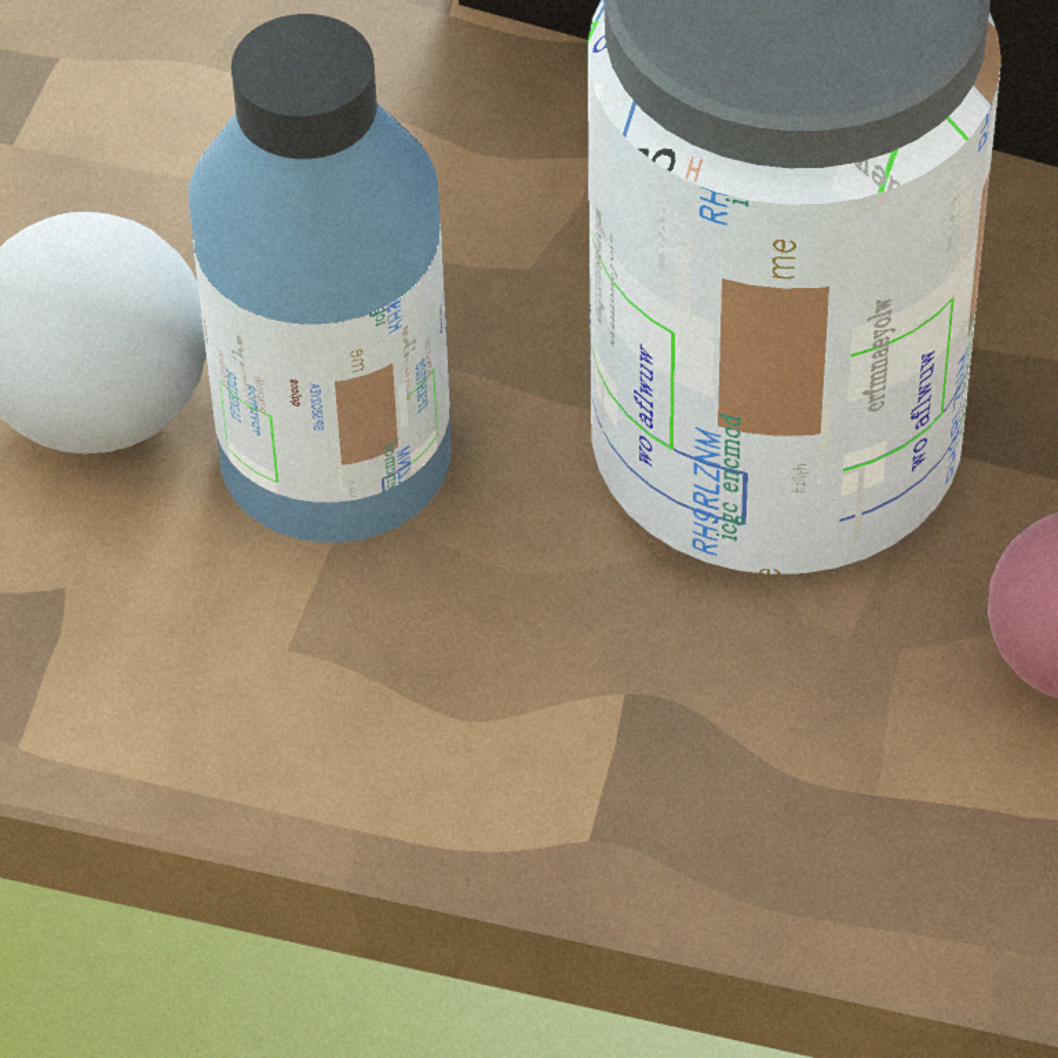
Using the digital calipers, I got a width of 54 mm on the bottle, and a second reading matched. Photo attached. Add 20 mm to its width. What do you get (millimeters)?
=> 74 mm.
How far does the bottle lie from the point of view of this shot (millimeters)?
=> 909 mm.
